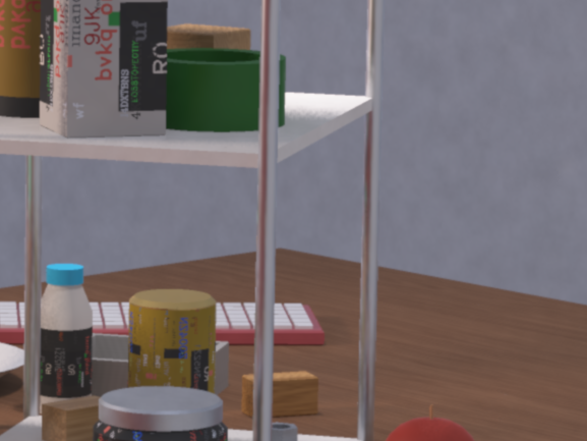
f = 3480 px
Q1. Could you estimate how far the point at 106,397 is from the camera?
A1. 2.31 m

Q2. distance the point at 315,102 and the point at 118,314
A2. 0.6 m

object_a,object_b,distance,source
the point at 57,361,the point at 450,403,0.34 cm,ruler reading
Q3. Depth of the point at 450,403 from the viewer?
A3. 2.91 m

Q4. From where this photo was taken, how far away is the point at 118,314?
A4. 3.18 m

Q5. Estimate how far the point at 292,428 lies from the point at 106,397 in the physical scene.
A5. 0.41 m

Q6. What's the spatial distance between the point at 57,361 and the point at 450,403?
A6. About 0.34 m, going by the photo. Is 0.34 cm a typo?

